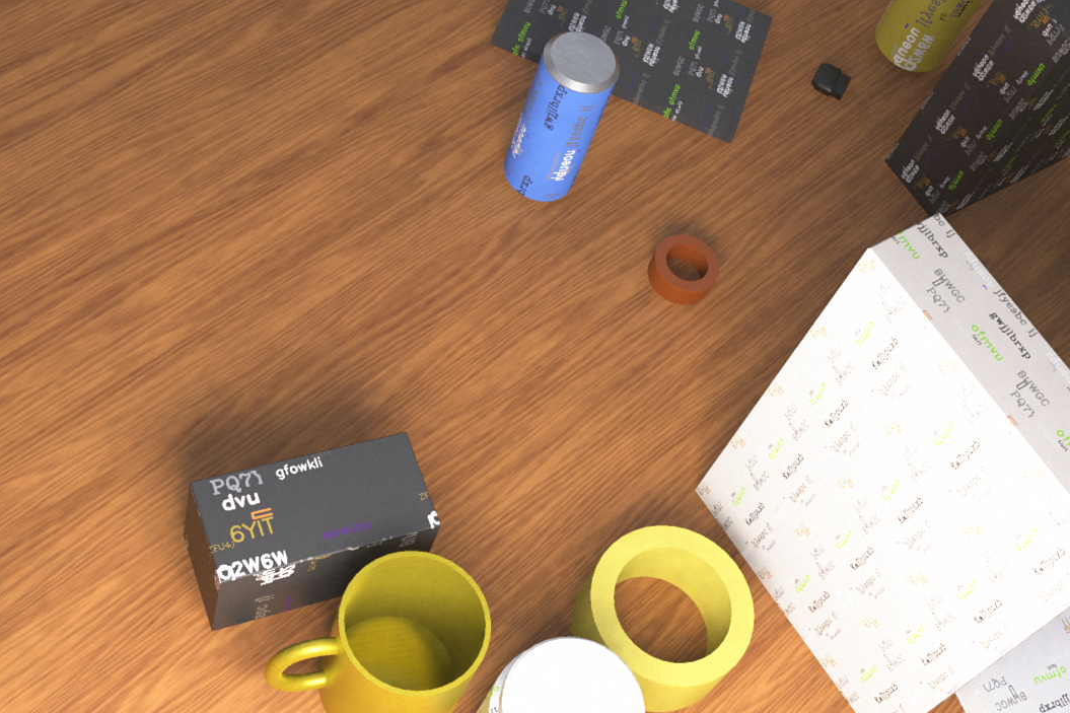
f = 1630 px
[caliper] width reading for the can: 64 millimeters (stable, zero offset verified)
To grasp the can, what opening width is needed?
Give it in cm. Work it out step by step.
Real size ≈ 6.4 cm (given)
So the width is 6.4 cm.
